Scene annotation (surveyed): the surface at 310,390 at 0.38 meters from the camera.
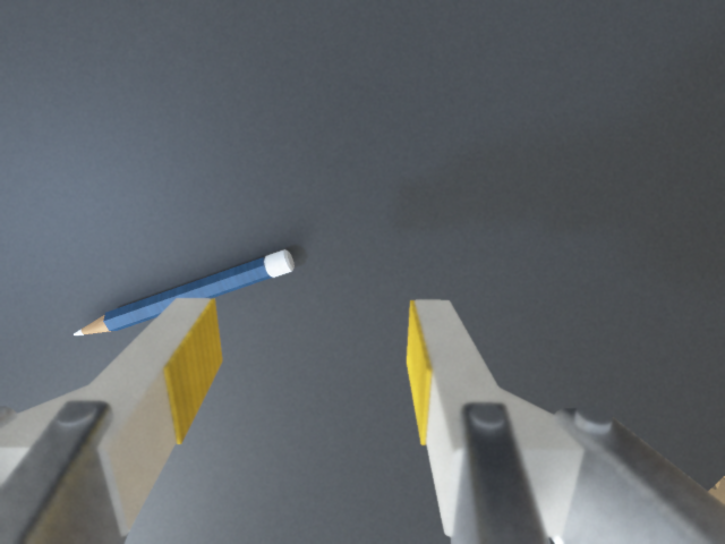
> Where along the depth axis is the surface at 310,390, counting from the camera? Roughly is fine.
0.38 meters
